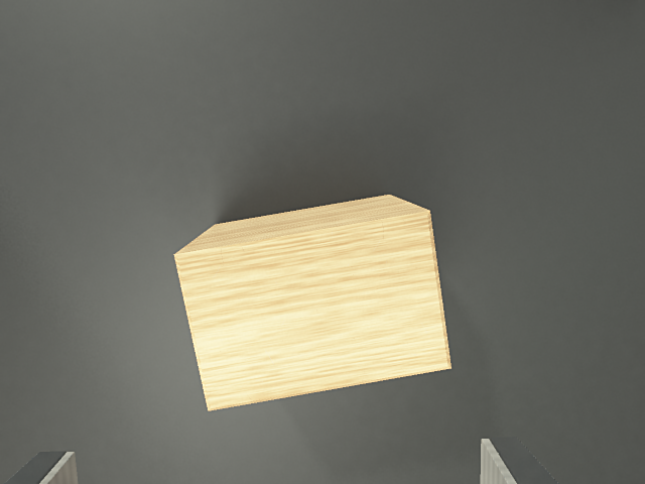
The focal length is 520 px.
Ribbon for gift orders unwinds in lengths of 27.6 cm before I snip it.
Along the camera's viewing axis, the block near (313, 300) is 17 cm out.
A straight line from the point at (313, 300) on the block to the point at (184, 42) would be 13.8 cm long.
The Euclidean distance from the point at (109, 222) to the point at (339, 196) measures 10.8 cm.
